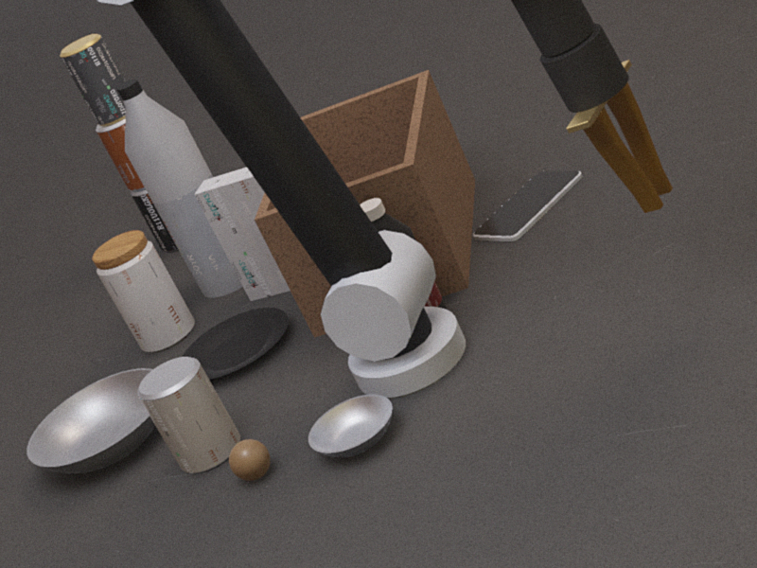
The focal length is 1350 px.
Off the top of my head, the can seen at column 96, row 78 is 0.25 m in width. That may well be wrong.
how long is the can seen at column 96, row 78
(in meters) 0.13
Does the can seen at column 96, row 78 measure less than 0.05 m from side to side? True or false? False.
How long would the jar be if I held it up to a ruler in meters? 0.16
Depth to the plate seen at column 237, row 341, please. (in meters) 1.7
